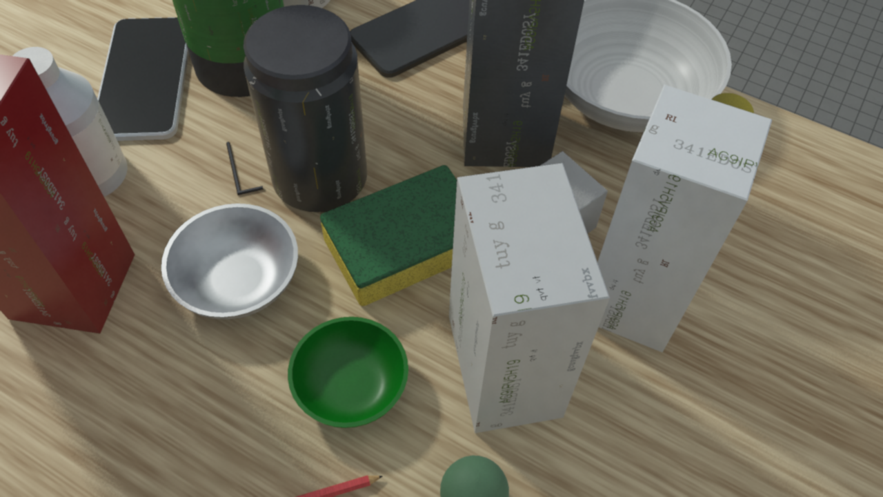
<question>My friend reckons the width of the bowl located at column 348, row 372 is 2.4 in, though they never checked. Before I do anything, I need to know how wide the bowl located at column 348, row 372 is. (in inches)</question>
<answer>3.2 in.</answer>
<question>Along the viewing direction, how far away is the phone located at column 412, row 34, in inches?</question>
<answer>29.3 in.</answer>
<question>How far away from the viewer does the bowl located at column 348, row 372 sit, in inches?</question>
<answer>22.1 in.</answer>
